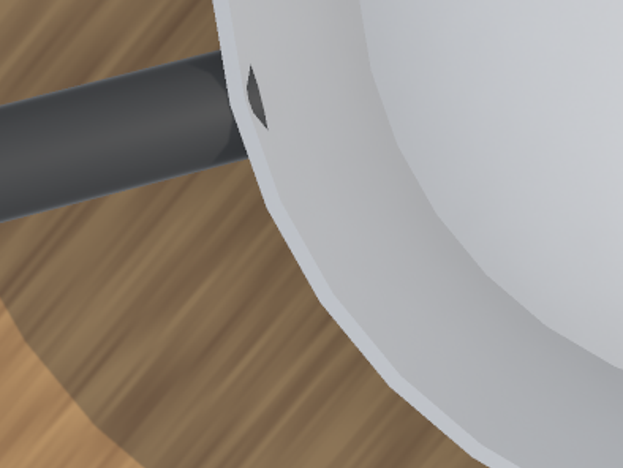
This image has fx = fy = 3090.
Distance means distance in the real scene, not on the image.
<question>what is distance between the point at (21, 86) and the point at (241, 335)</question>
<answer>Estimated: 6.9 centimetres.</answer>
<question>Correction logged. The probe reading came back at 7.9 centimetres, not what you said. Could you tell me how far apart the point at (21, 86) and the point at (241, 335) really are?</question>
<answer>7.9 centimetres</answer>
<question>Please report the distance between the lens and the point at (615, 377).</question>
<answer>72.5 centimetres from the camera.</answer>
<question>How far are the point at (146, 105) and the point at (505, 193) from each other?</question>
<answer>Straight line: 9.6 centimetres.</answer>
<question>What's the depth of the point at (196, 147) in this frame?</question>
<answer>The depth is 68.3 centimetres.</answer>
